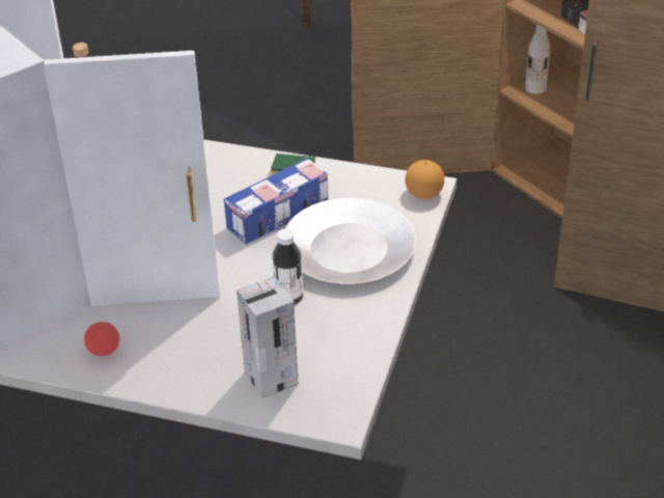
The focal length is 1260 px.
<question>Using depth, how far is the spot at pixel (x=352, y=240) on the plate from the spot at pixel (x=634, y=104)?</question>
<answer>That's roughly 2.8 feet.</answer>
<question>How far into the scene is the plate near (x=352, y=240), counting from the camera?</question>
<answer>Depth: 8.2 feet.</answer>
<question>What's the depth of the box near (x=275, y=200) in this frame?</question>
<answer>The depth is 8.2 feet.</answer>
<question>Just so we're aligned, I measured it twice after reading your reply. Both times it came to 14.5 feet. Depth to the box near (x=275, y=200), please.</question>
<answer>That's 14.5 feet.</answer>
